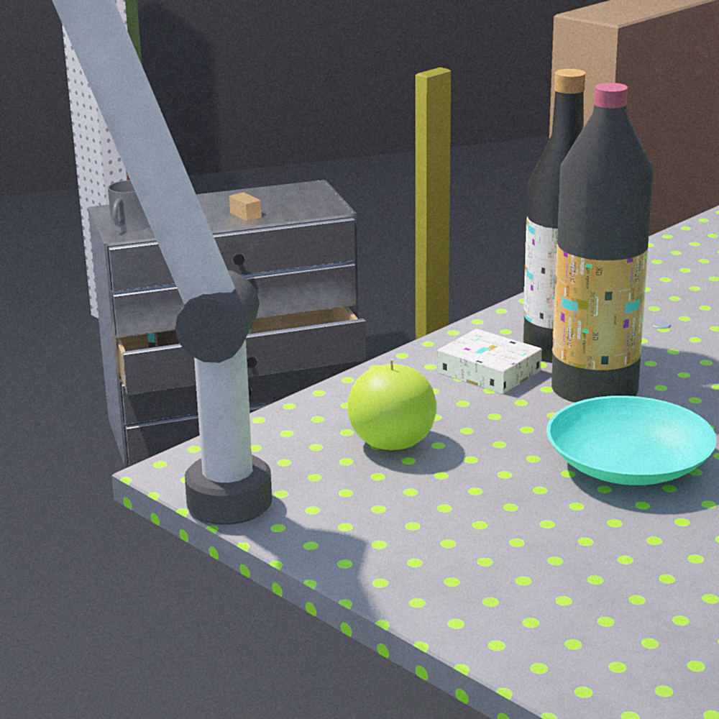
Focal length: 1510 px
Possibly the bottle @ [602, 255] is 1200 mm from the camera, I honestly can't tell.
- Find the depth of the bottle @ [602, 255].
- Relative to the camera, the bottle @ [602, 255] sits at a depth of 1431 mm.
